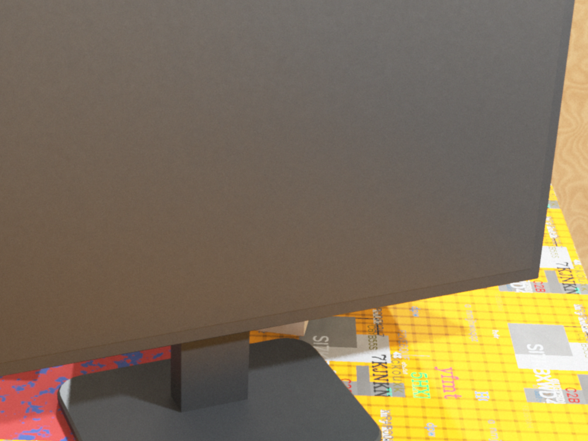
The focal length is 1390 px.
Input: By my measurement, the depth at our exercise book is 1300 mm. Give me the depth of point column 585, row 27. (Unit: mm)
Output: about 2220 mm
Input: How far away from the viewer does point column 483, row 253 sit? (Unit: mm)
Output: about 1109 mm
